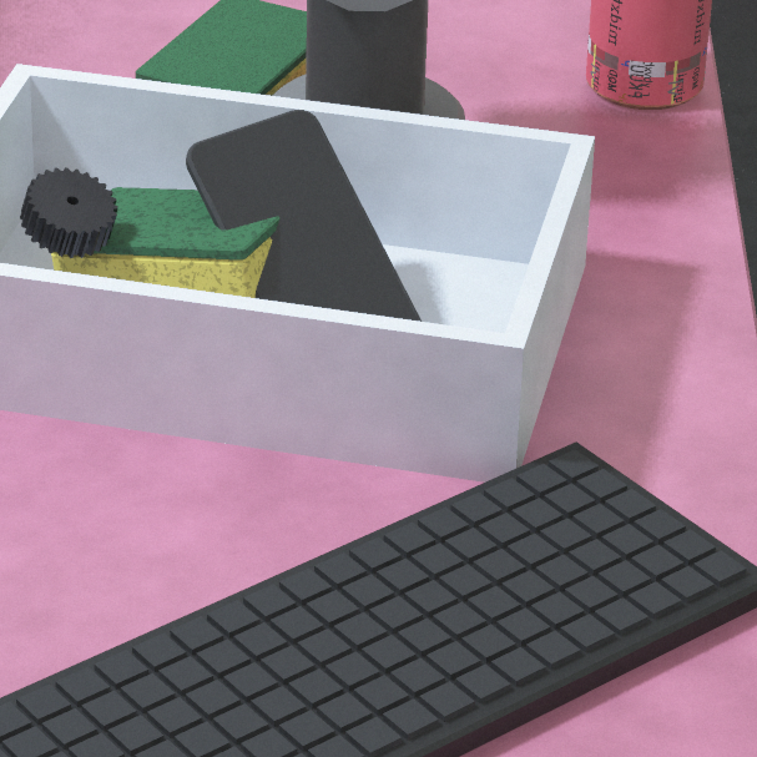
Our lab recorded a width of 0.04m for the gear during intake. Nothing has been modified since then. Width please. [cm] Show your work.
True span = 4.0 cm (from the question)
No estimate is needed, so the answer is 4.0 cm.
